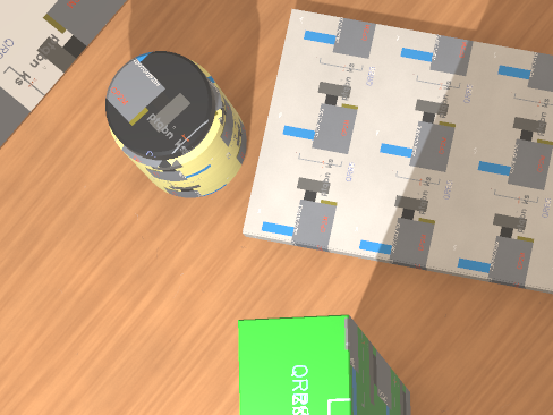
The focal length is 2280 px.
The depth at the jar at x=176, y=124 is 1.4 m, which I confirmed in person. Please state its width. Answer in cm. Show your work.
Distance from the camera ≈ 140.0 cm (from the question)
Edge pixels: (135, 162), (217, 84)
Size in pixels = √((217 - 135)² + (162 - 84)²) = 113 px
True size = distance from the camera × size in pixels / focal length = 140.0 × 113 / 2280 = 6.9 cm
